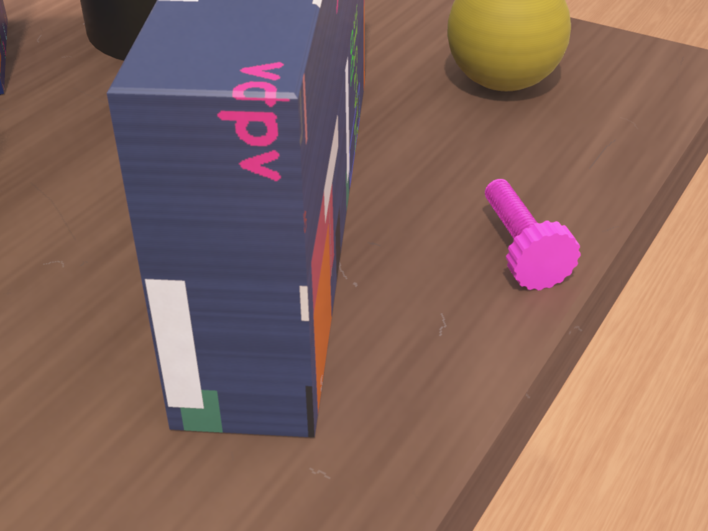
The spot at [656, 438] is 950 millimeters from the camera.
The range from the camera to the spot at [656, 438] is 950 millimeters.
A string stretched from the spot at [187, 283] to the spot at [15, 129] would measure 140 millimeters.
